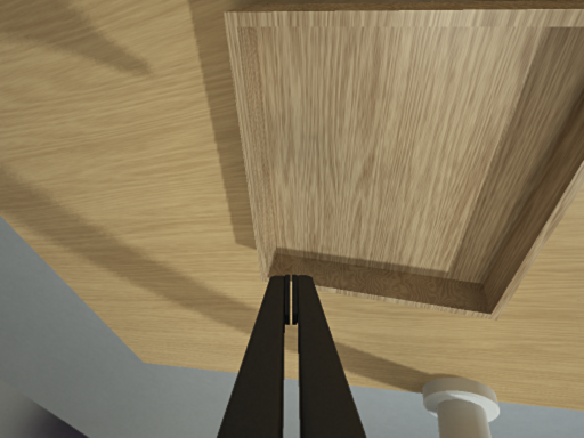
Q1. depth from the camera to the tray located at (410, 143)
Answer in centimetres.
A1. 23.5

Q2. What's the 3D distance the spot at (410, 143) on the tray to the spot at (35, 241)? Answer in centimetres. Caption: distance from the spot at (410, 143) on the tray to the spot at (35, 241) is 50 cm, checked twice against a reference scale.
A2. 50

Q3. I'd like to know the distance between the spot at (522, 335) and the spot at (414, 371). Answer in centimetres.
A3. 14.4

